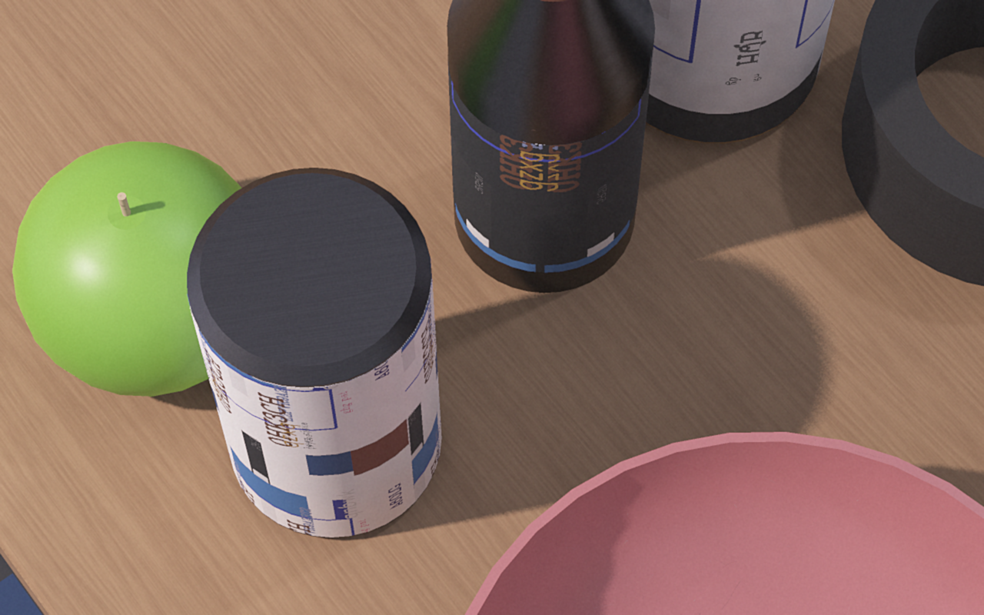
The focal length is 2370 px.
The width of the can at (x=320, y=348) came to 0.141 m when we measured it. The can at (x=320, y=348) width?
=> 0.141 m.
